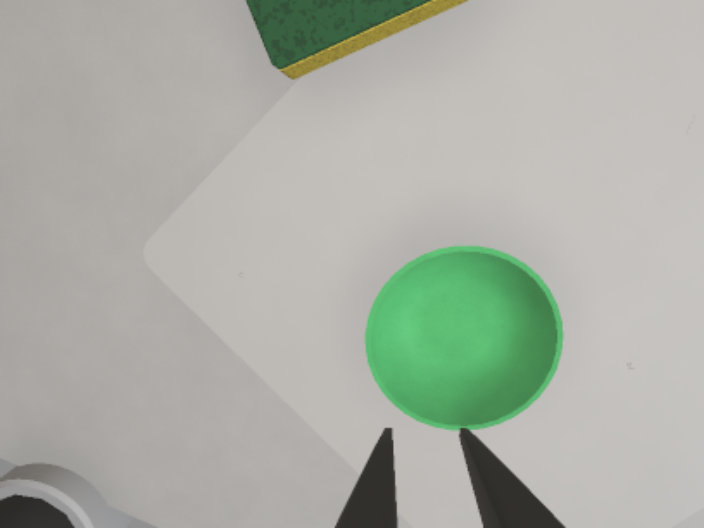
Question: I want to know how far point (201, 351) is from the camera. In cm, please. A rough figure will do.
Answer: 31 cm

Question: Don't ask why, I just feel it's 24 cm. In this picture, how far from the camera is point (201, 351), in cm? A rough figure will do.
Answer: 31 cm

